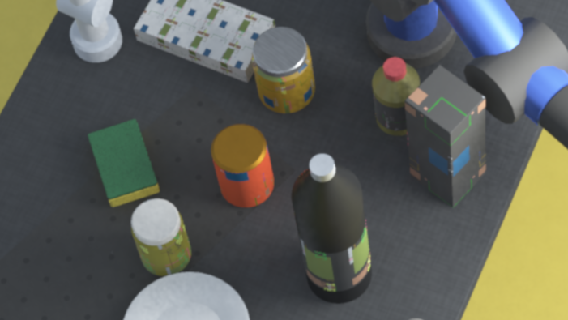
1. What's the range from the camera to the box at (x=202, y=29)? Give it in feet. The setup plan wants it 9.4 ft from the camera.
About 9.5 ft.
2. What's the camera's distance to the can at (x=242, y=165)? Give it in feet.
About 8.9 ft.
